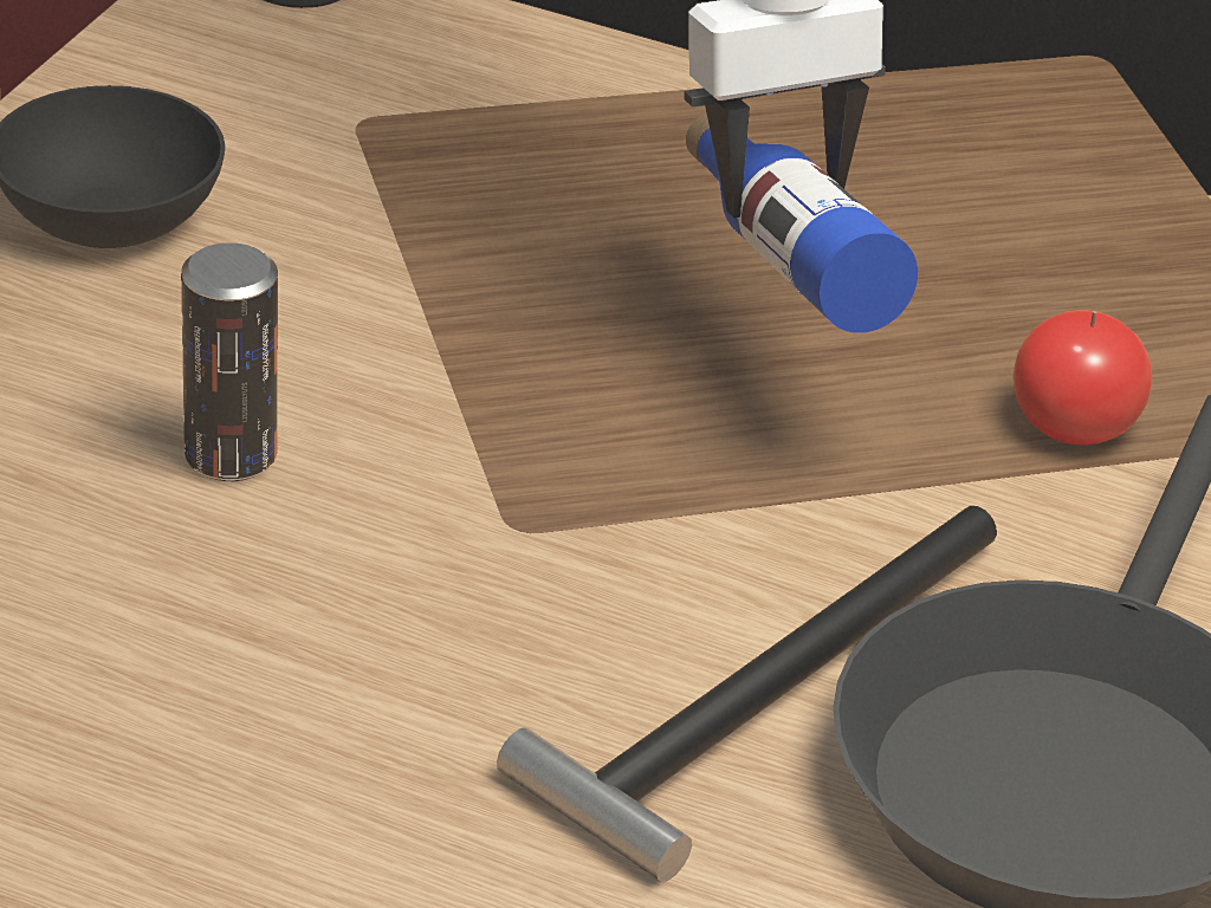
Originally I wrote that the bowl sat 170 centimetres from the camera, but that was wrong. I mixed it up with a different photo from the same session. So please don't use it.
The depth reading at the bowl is 210 centimetres.
